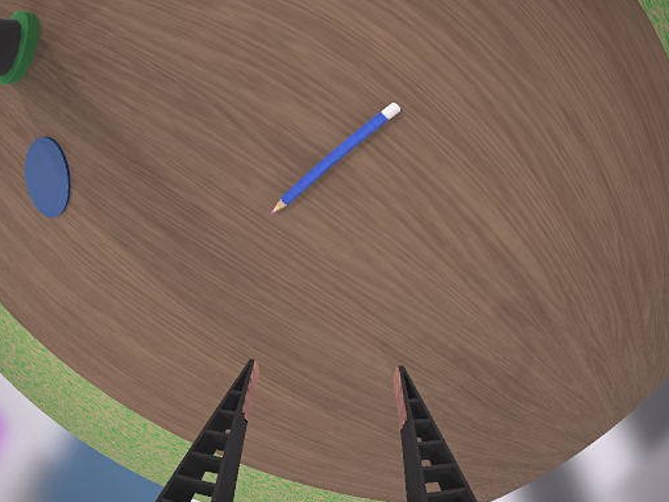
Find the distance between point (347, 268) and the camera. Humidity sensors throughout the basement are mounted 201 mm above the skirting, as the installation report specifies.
around 256 mm
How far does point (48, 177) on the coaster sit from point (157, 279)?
around 183 mm
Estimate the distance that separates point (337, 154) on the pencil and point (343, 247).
around 78 mm
